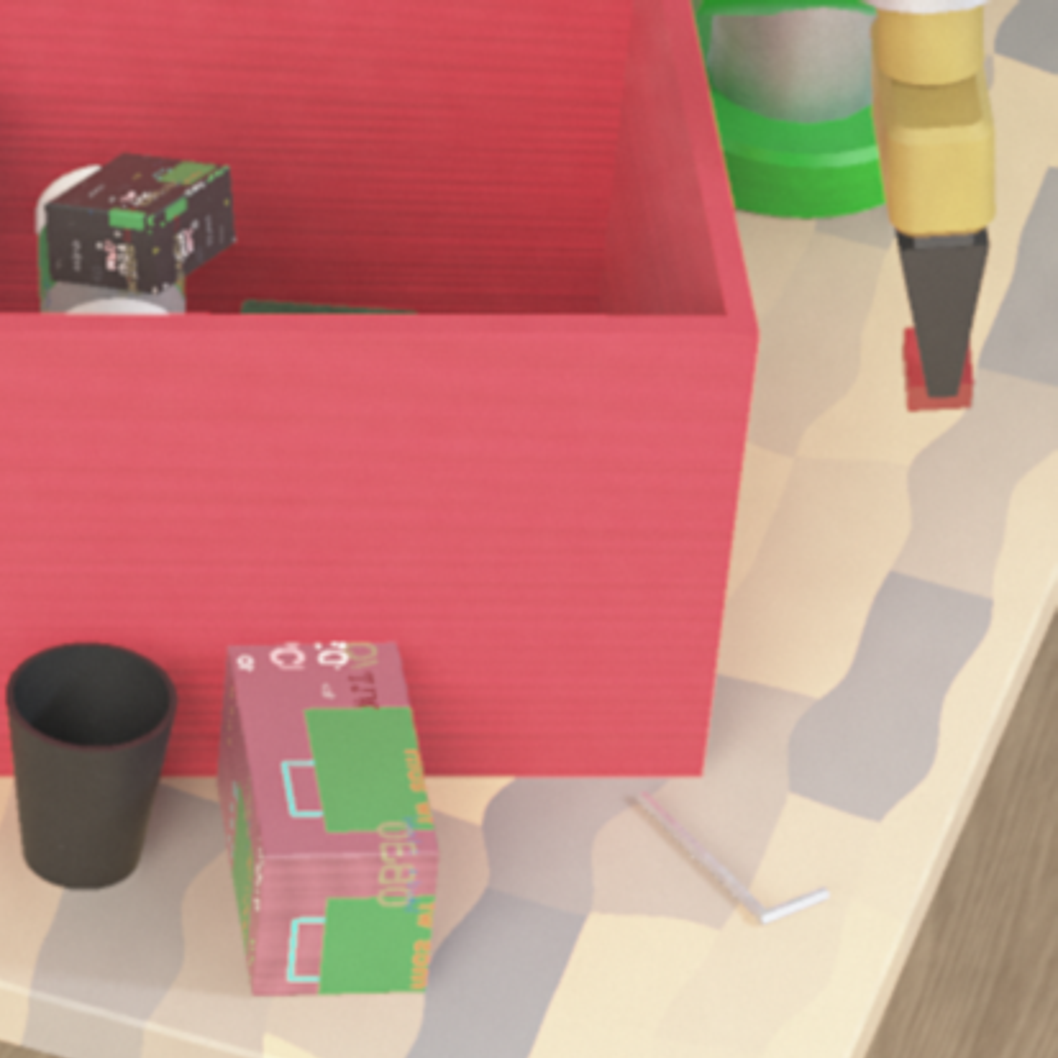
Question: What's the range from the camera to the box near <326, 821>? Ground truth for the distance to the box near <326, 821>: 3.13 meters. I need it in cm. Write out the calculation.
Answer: Distance from the camera = 313.0 cm, as given
Answer: 313.0 cm
